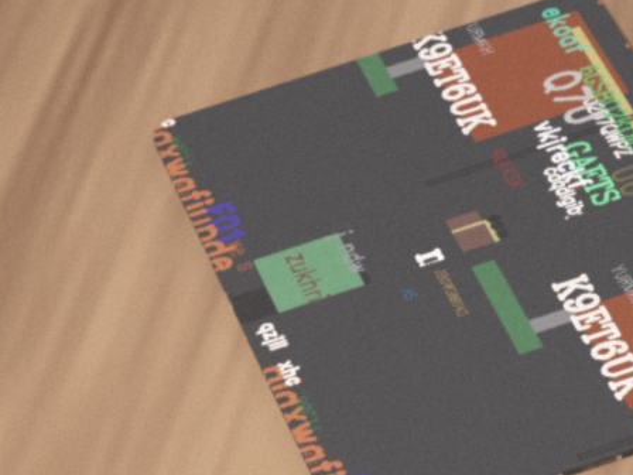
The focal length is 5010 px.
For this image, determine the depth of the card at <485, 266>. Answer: Roughly 53.9 centimeters.
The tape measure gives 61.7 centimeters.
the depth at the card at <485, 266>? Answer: 61.7 centimeters.
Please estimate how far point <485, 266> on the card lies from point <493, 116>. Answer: Roughly 3.3 centimeters.
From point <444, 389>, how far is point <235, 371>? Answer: Roughly 2.9 centimeters.
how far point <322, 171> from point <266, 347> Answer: Roughly 3.7 centimeters.
